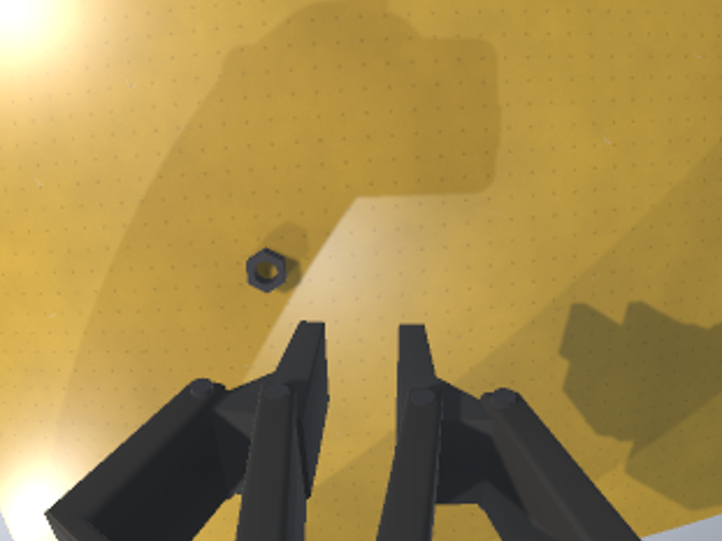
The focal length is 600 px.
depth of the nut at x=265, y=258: 253 mm.
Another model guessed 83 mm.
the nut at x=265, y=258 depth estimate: 253 mm.
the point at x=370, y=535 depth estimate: 310 mm.
